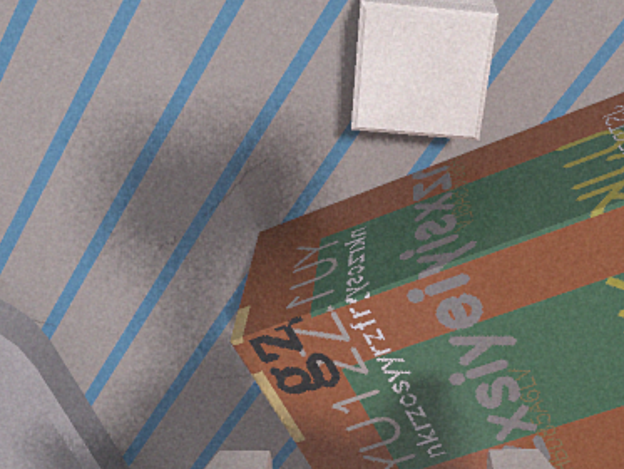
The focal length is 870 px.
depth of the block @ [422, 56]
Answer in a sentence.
Along the camera's viewing axis, the block @ [422, 56] is 0.17 m out.
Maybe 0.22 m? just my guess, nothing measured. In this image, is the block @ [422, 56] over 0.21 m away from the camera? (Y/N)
N
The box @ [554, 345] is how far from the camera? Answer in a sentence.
The depth of the box @ [554, 345] is 0.18 m.
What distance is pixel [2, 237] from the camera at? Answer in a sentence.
The camera sees pixel [2, 237] at a depth of 0.24 m.
